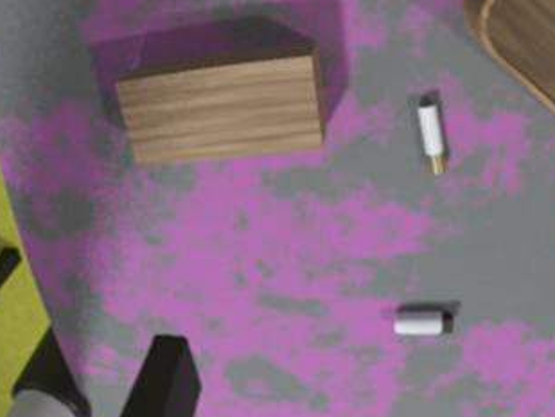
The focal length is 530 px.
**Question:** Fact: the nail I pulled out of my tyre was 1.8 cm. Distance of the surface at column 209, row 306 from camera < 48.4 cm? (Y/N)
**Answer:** Y.

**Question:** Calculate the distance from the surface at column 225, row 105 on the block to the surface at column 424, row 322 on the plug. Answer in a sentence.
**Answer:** My estimate is 21 cm.

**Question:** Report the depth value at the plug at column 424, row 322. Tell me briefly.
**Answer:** 36.5 cm.

